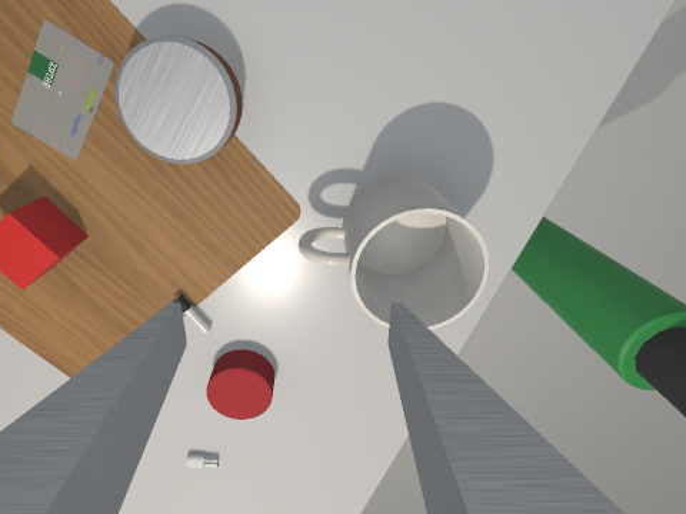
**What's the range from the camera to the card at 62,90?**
It's roughly 300 mm from the lens.

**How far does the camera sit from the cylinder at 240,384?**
386 mm from the camera.

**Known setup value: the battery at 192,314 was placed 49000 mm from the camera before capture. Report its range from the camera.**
About 376 mm, going by the photo. Is 49000 mm a typo?

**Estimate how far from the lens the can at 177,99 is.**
The camera is 278 mm from the can at 177,99.

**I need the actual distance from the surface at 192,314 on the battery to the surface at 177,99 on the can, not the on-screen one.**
It's about 192 mm.

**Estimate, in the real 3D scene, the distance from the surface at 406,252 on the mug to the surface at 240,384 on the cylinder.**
Around 198 mm, point to point.

